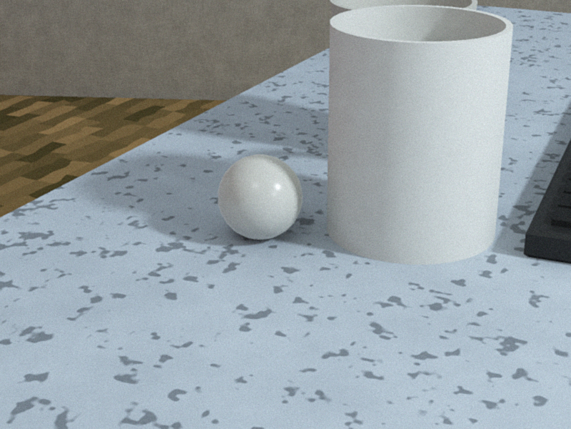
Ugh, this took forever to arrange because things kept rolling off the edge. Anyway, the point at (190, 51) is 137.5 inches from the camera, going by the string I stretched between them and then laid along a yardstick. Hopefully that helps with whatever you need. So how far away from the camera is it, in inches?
137.5 inches.
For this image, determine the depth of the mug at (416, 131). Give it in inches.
16.7 inches.
